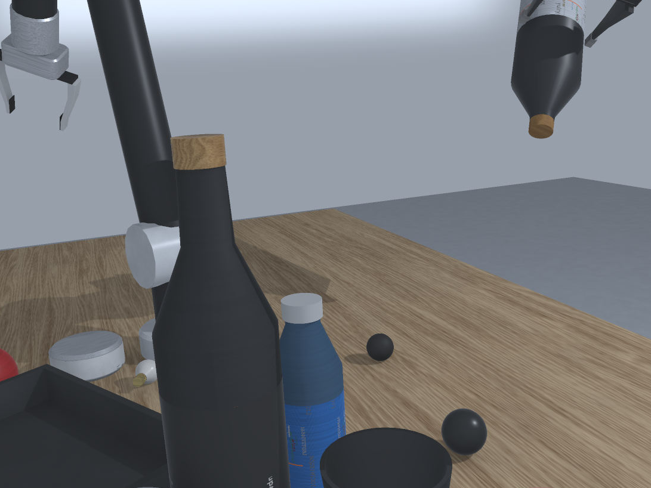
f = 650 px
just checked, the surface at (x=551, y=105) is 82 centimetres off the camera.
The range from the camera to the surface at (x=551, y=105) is 82 centimetres.
